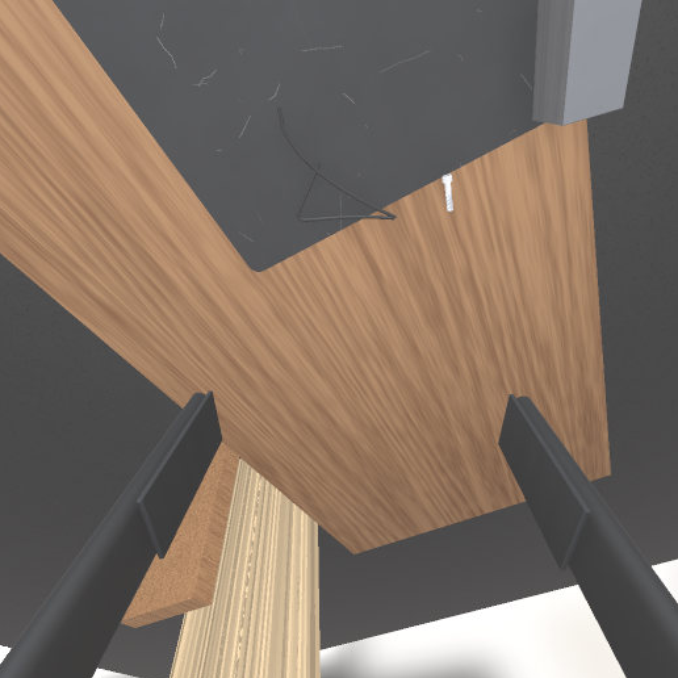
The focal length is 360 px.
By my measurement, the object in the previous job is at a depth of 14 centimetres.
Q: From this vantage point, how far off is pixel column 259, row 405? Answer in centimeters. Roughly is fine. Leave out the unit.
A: 51
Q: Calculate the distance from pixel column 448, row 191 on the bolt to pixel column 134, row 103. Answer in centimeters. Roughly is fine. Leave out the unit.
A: 28
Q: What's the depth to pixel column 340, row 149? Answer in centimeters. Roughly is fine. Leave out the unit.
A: 32
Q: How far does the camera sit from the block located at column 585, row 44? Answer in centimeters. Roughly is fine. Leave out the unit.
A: 25
